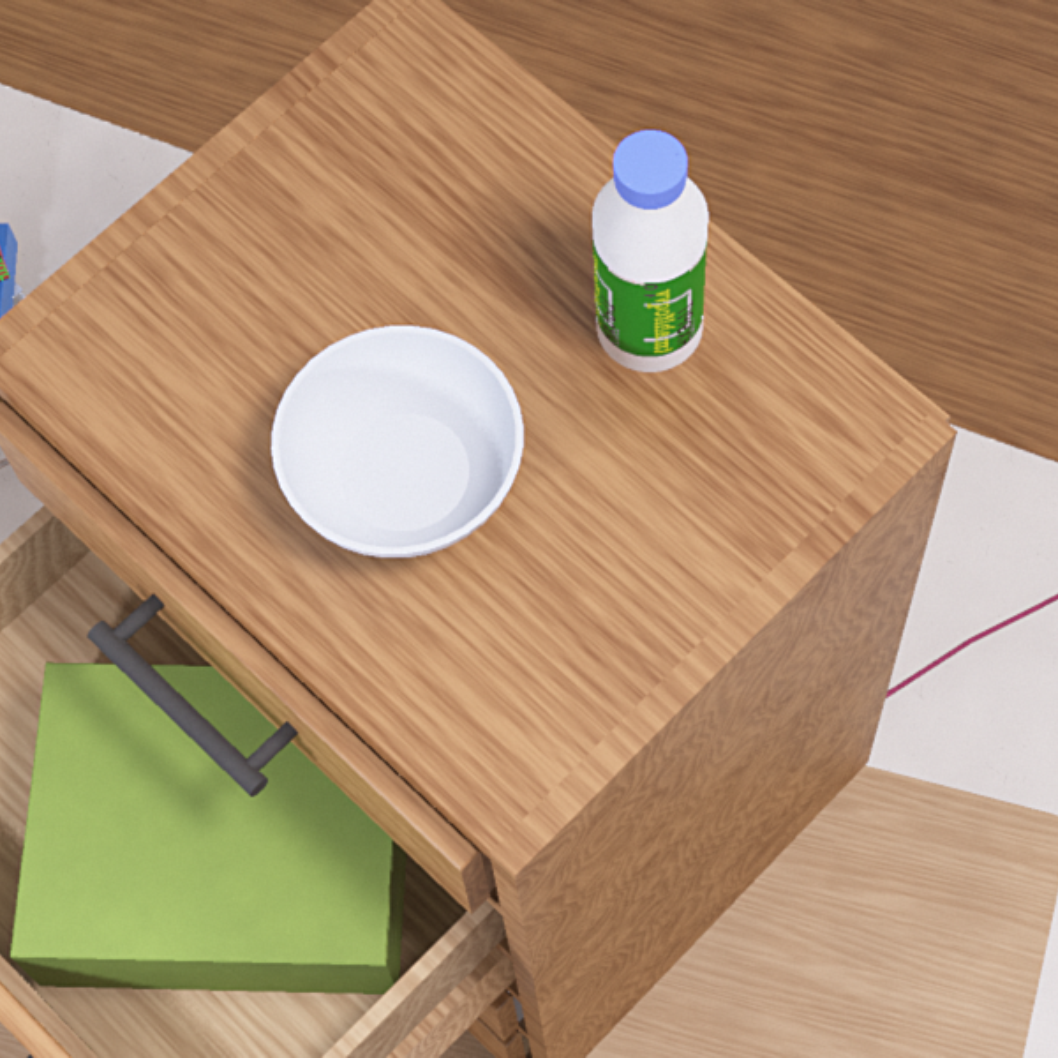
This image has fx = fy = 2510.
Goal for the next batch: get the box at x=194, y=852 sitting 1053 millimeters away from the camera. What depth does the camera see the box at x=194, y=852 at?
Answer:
1187 millimeters
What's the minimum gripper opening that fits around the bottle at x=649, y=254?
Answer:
47 millimeters
